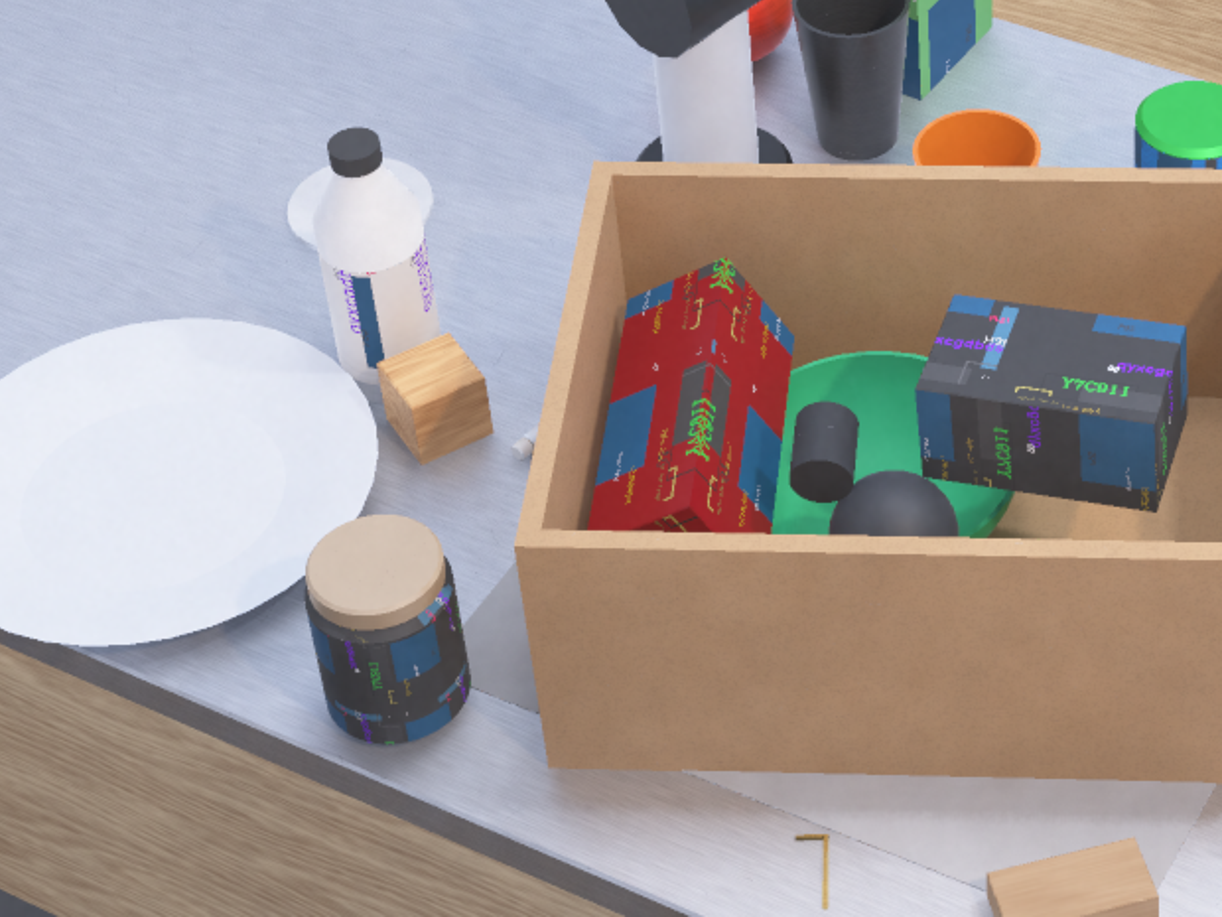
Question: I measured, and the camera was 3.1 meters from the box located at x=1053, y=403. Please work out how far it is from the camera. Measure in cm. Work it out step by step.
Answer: Depth: about 310.0 cm, as given
Answer: 310.0 cm
